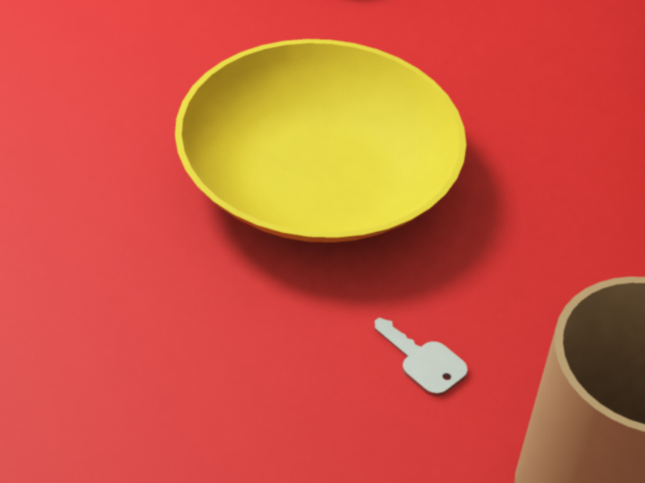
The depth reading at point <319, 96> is 71.2 cm.
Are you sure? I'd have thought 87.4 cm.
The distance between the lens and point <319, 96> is 71.2 cm.
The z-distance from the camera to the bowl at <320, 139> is 69.9 cm.
